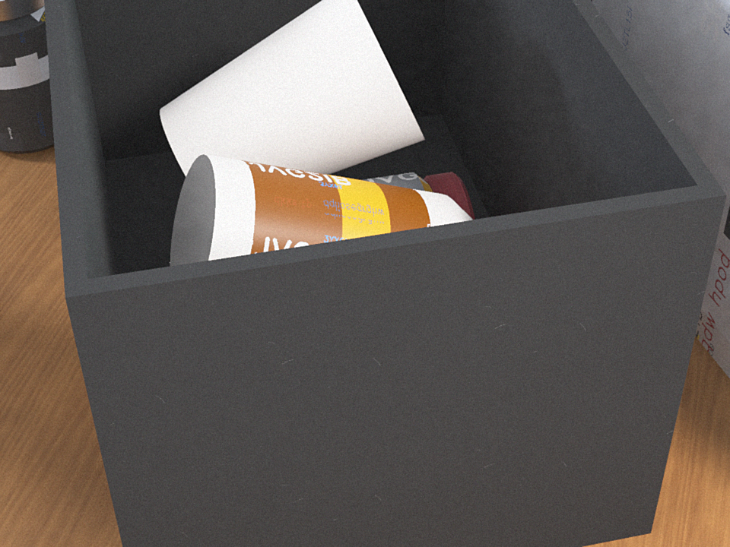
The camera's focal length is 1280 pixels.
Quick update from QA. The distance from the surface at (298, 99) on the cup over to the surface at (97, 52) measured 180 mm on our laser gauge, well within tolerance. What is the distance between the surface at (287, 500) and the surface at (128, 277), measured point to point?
The straight-line distance between the surface at (287, 500) and the surface at (128, 277) is 120 mm.
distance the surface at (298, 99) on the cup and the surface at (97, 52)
Measured in 3D, the distance from the surface at (298, 99) on the cup to the surface at (97, 52) is 180 mm.
